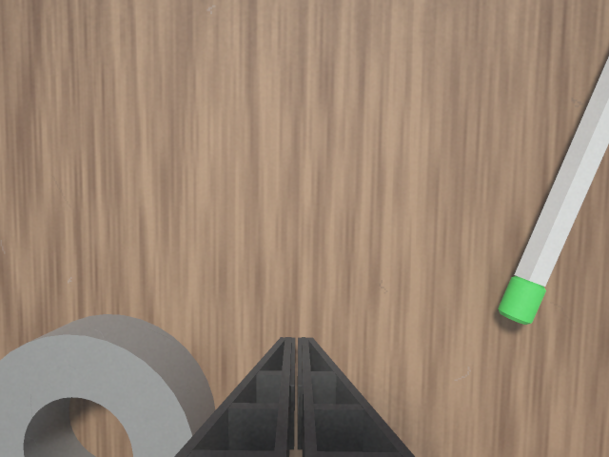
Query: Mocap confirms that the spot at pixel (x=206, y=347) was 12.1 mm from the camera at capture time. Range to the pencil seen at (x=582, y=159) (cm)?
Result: 10.2 cm
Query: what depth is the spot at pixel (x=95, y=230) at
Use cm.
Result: 12.1 cm
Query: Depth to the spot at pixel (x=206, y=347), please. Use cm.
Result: I think there's been a mix-up: it looks like 12.1 cm, not 12.1 mm.
